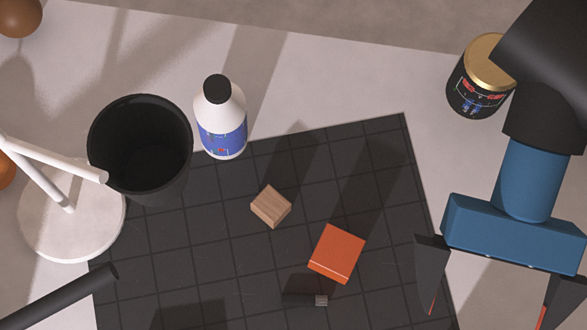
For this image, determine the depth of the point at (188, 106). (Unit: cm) around 105.2 cm
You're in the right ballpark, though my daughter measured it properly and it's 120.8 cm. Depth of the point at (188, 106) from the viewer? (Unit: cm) 120.8 cm
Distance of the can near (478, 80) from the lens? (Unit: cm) around 109.9 cm
